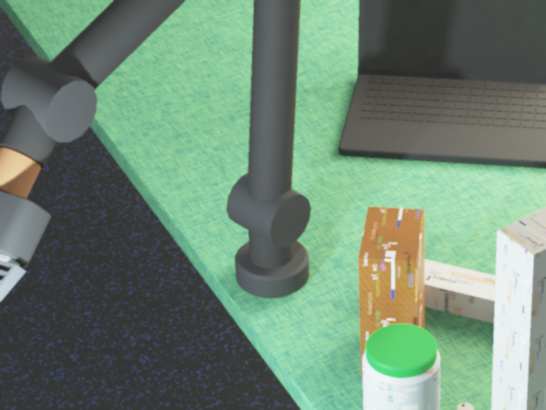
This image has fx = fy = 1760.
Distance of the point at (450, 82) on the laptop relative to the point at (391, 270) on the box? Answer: 2.2 ft
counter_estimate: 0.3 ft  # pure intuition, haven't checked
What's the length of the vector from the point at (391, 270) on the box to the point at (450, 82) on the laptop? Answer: 2.2 ft
